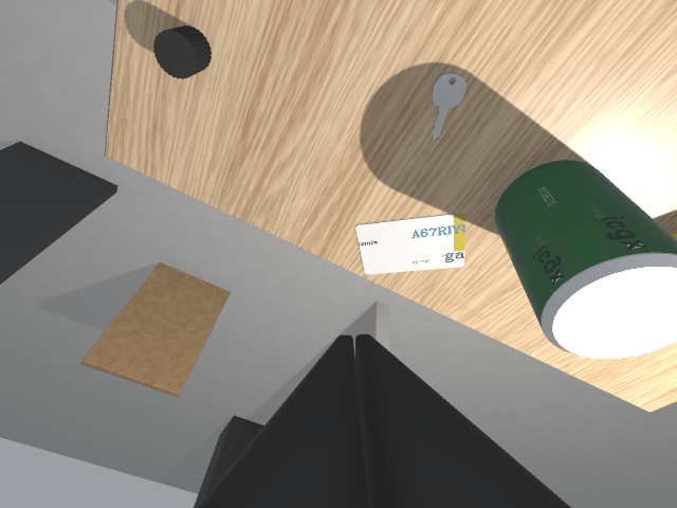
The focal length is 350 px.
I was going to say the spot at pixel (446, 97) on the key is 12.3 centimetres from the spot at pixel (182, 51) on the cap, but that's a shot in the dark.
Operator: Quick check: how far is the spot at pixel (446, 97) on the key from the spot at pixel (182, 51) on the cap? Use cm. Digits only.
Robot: 15.9
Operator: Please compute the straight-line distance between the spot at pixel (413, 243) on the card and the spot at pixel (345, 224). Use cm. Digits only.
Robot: 5.9
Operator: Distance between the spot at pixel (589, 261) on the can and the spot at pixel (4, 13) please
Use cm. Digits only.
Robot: 162.9
